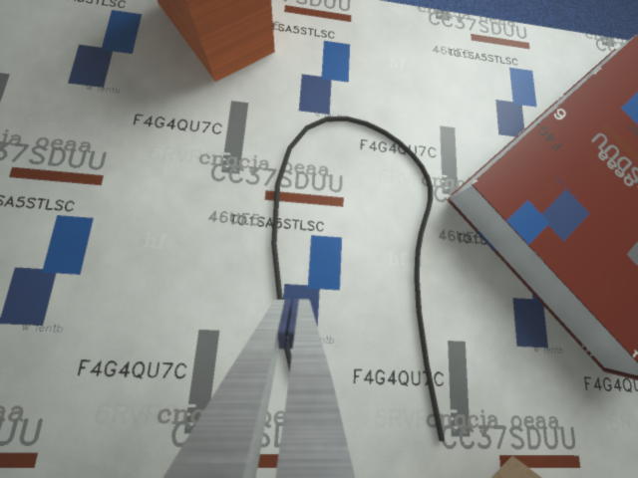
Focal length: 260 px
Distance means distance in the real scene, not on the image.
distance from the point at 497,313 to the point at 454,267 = 1.7 inches.
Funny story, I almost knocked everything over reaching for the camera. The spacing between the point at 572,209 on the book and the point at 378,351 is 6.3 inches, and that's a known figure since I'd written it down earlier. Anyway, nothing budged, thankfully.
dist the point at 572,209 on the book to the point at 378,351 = 6.3 inches.
